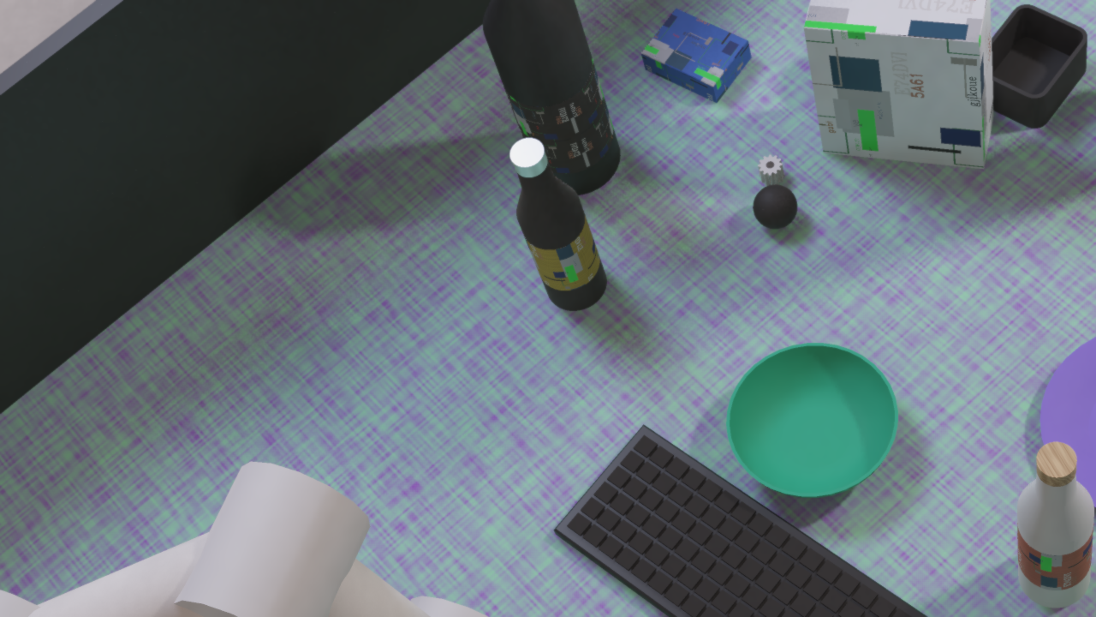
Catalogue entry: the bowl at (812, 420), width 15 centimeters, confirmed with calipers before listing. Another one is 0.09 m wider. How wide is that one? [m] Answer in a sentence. It works out to 0.24 m.
